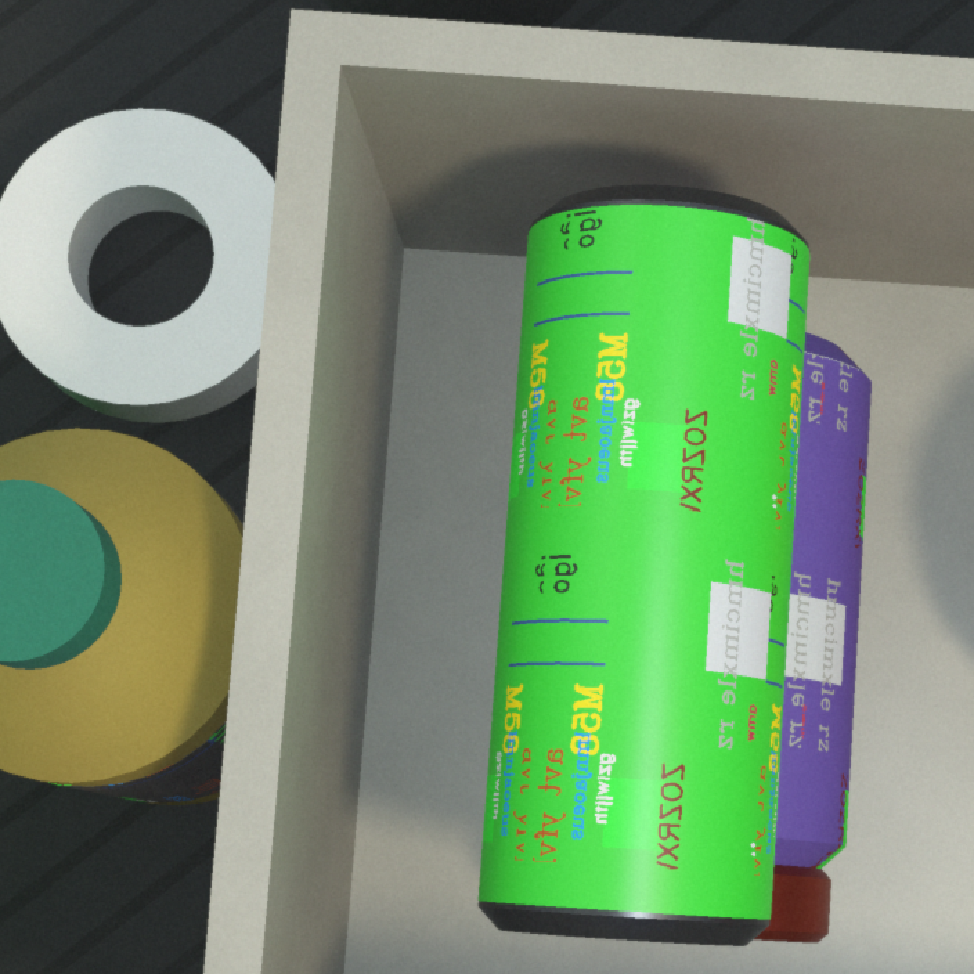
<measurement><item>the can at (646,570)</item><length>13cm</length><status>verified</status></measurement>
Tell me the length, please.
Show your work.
Real size = 13.0 cm (your figure)
No estimate is needed, so the answer is 13.0 cm.
